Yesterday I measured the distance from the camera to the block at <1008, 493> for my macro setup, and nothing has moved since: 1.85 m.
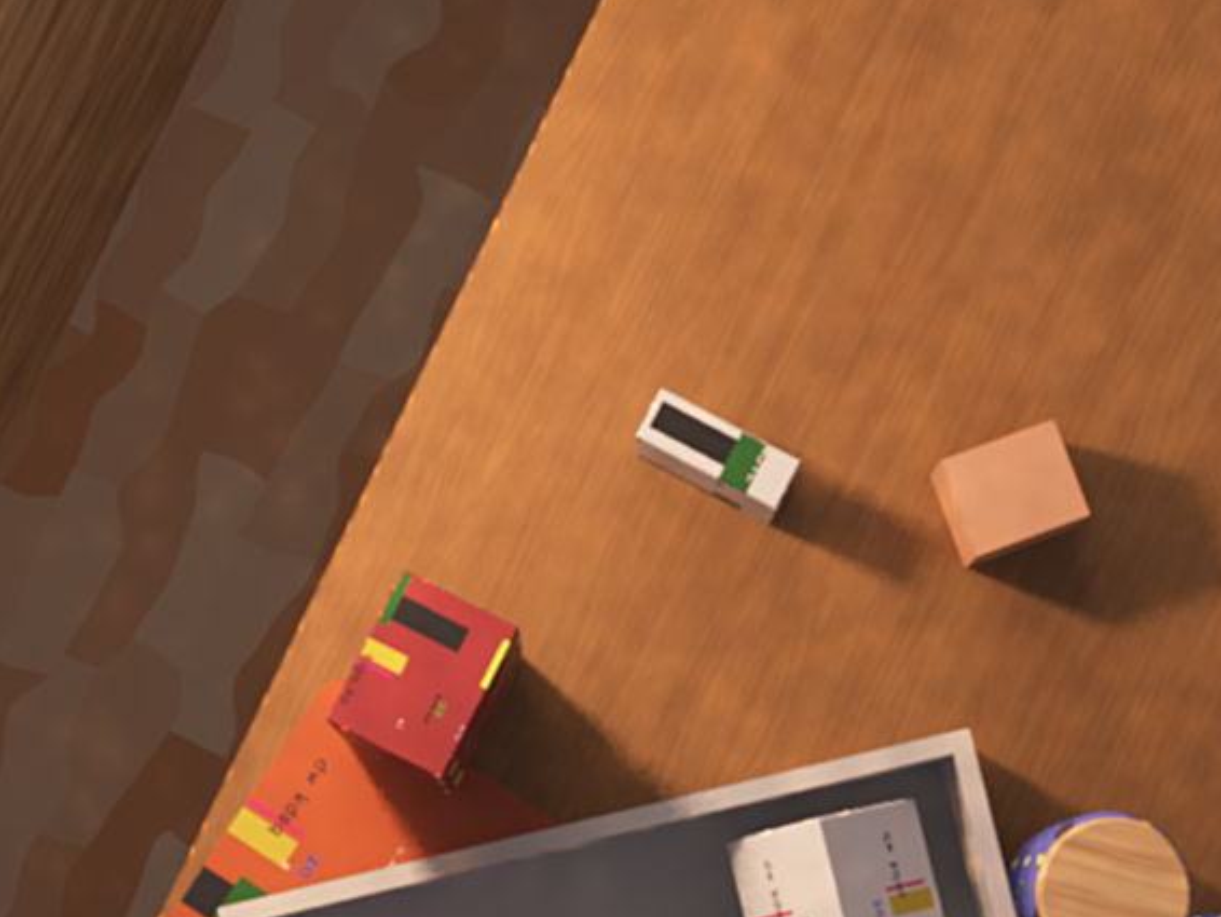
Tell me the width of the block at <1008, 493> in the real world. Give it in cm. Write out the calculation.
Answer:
Depth ≈ 185.0 cm (your figure)
Opposite edges: (945, 517), (1071, 470)
Size in the image = sqrt((1071 - 945)^2 + (517 - 470)^2) = 134 px
Focal length ≈ 3820 px
True size = depth * size in the image / focal length = 185.0 * 134 / 3820 = 6.5 cm
